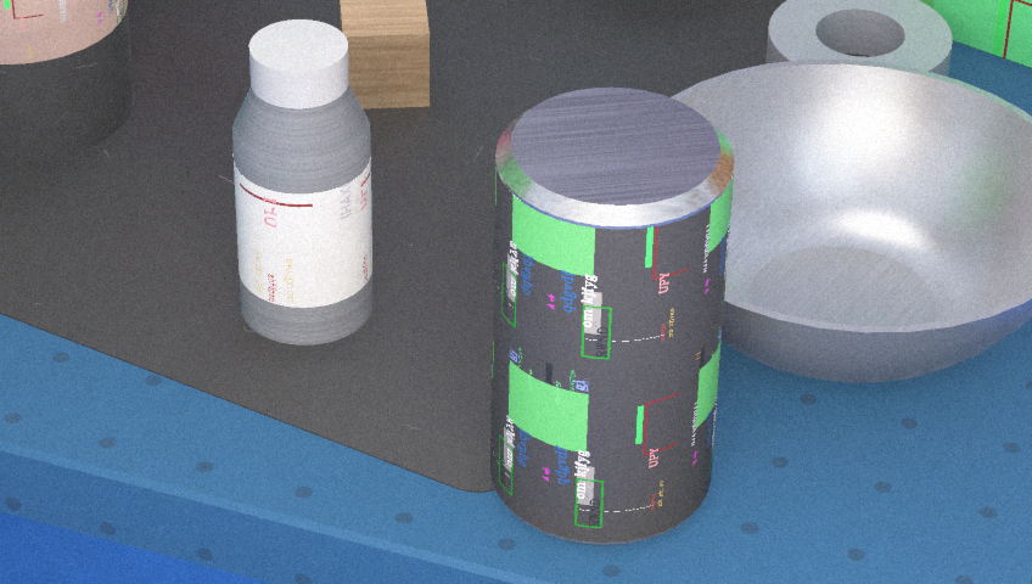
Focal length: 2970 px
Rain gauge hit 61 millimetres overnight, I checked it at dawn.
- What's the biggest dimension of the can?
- Probably 133 millimetres.
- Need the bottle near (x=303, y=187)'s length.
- It comes to about 104 millimetres.
